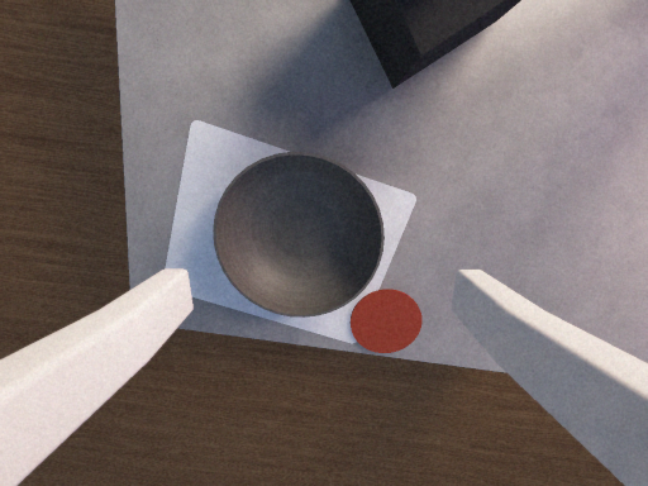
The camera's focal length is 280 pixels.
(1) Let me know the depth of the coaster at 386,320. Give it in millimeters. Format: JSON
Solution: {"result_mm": 369}
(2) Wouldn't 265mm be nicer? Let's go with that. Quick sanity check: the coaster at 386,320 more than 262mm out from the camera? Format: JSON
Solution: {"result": true}
